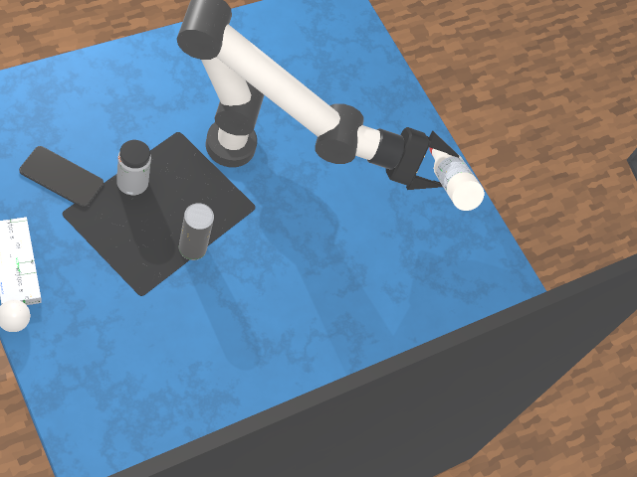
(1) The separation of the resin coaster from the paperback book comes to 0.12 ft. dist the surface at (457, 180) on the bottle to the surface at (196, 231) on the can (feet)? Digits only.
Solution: 1.6
